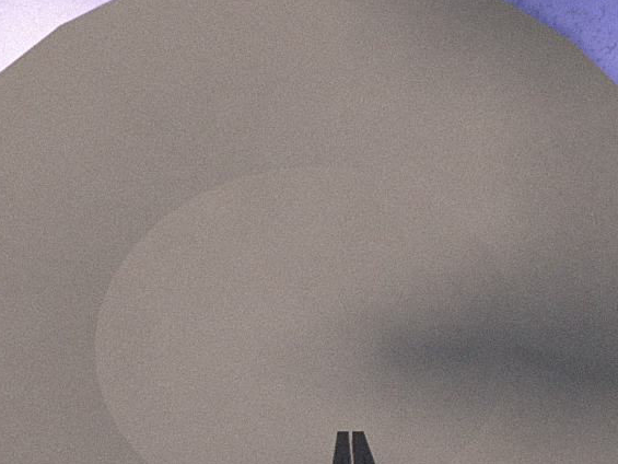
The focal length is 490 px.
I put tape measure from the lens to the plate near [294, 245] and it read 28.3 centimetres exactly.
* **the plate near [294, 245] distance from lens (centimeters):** 28.3
